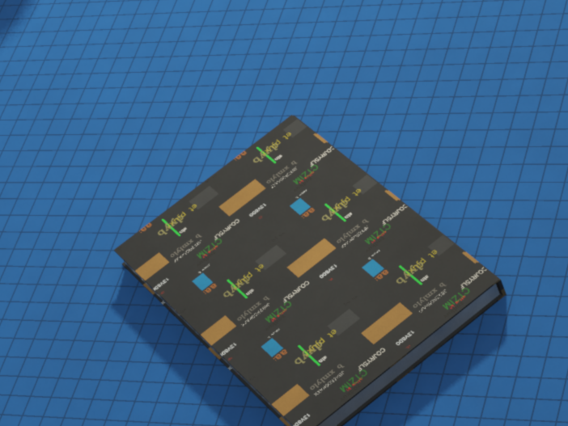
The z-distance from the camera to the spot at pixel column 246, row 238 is 1101 millimeters.
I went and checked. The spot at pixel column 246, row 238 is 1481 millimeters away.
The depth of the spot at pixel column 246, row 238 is 1481 millimeters.
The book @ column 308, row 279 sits 1436 millimeters from the camera.
